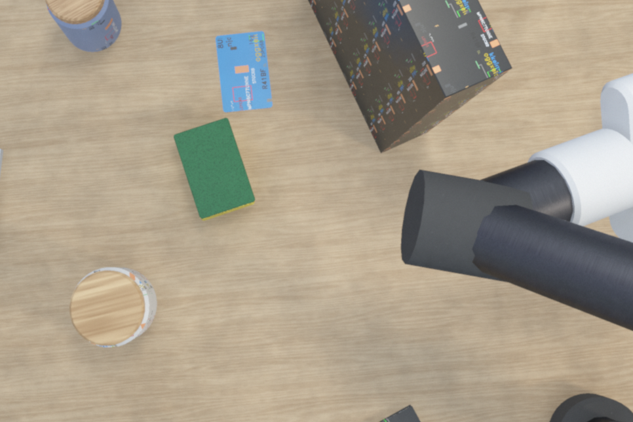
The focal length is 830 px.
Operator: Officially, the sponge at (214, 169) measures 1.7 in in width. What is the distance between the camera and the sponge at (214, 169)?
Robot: Along the camera's viewing axis, the sponge at (214, 169) is 24.1 in out.
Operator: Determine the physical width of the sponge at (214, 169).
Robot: The width of the sponge at (214, 169) is 1.7 in.
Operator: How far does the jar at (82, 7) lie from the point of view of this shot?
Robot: Along the camera's viewing axis, the jar at (82, 7) is 22.6 in out.
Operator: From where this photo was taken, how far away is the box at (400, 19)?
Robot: Measured from the camera, the box at (400, 19) is 17.9 in away.
